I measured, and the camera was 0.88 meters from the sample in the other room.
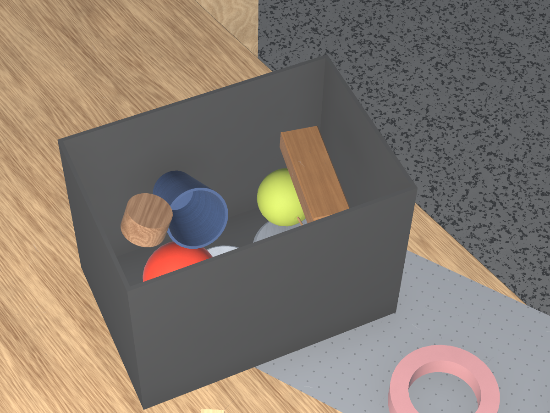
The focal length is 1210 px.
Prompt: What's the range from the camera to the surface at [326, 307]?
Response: 1.28 meters

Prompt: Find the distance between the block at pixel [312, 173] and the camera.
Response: 1.25 meters

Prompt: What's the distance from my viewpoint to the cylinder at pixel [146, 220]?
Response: 1.2 meters

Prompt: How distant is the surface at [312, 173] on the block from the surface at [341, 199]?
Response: 0.04 meters

